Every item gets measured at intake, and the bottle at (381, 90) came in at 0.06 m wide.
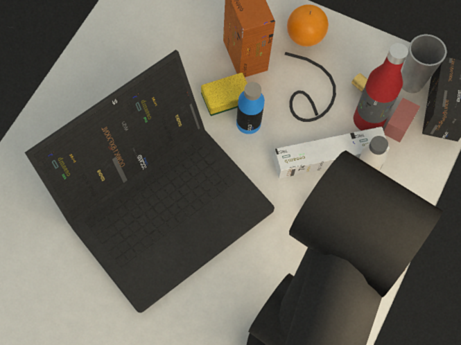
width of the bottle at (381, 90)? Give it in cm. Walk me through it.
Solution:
Actual size = 6.0 cm (as stated)
Answer: 6.0 cm
